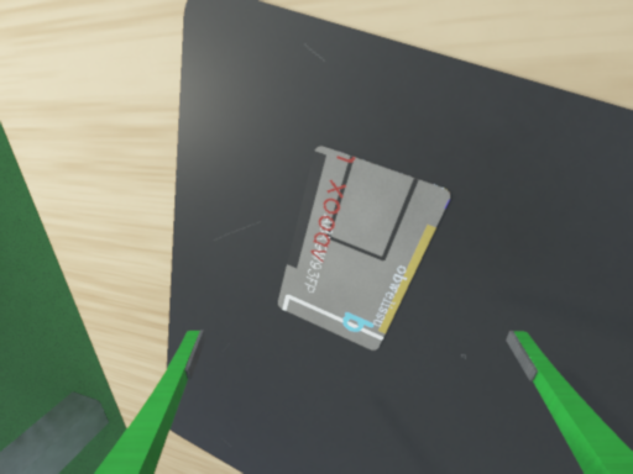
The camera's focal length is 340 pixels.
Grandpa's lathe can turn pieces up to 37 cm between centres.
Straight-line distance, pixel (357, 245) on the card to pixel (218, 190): 7 cm.
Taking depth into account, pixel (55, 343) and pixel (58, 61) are 188.3 cm apart.
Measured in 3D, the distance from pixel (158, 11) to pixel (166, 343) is 18.8 cm.
